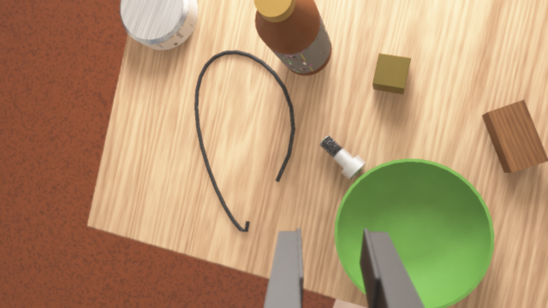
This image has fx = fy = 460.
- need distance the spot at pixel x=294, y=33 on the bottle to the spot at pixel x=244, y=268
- 26.6 centimetres
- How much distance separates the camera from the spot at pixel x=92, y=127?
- 163 centimetres
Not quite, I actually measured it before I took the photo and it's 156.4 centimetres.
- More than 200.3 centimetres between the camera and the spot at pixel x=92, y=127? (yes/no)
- no
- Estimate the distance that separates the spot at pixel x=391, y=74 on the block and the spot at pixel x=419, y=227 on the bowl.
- 15 centimetres
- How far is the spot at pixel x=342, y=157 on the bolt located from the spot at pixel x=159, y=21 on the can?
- 24 centimetres
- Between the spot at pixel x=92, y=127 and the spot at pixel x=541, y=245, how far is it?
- 143.9 centimetres
